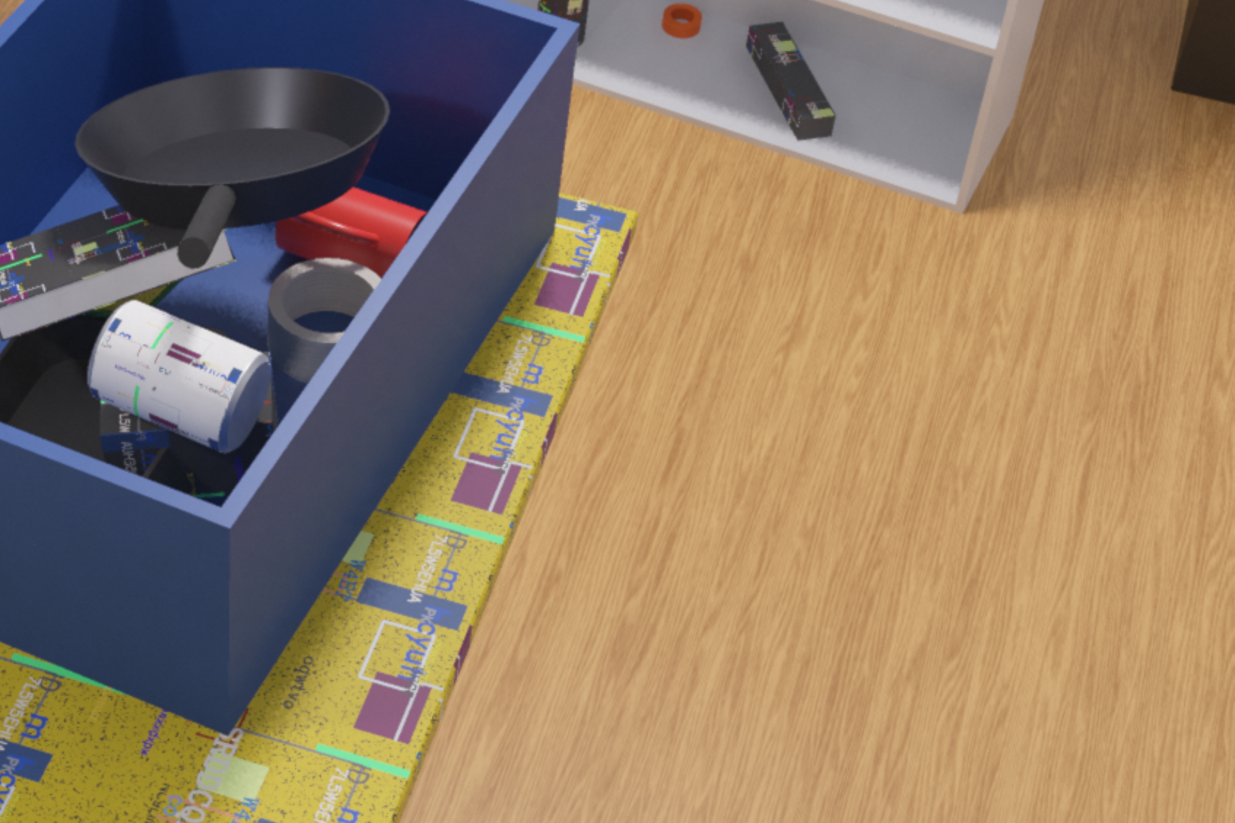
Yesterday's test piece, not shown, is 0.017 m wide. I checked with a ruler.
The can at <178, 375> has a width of 0.07 m.
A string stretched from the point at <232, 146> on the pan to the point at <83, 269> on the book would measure 0.2 m.
